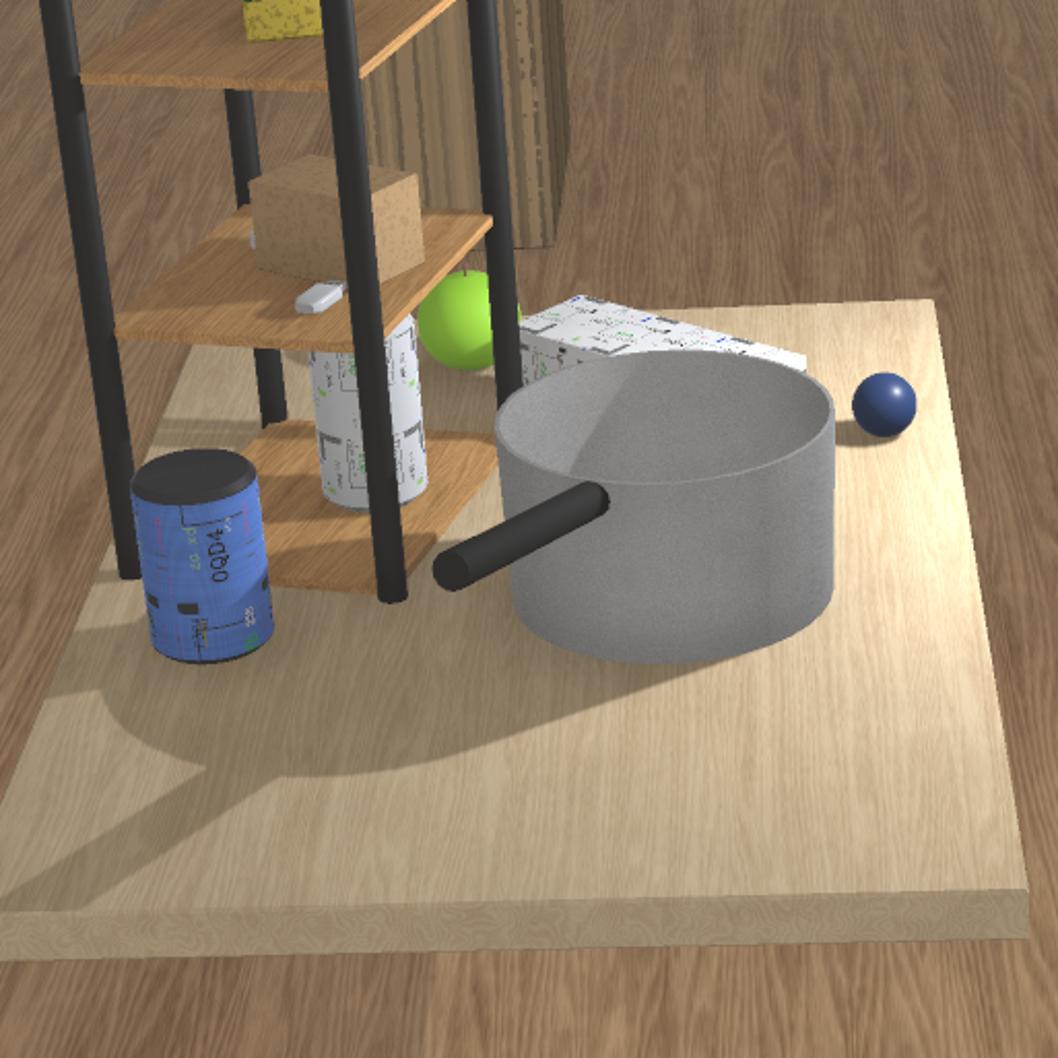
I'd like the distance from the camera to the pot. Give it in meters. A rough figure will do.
1.7
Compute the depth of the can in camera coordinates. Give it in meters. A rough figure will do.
1.8
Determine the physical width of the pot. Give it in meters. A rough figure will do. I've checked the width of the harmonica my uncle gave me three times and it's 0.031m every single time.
0.2
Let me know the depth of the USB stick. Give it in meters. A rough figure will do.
1.8
